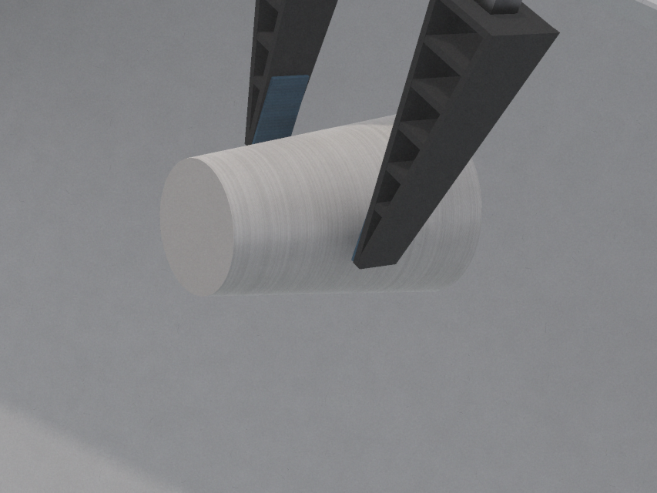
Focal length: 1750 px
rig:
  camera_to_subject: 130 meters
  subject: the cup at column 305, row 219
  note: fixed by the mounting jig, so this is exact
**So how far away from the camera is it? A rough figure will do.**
I think there's been a mix-up: it looks like 0.61 meters, not 130 meters.

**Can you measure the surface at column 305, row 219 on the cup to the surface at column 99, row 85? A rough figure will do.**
approximately 1.31 meters

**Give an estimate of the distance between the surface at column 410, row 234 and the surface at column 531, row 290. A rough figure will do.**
approximately 1.23 meters

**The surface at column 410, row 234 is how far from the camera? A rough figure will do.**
approximately 0.61 meters

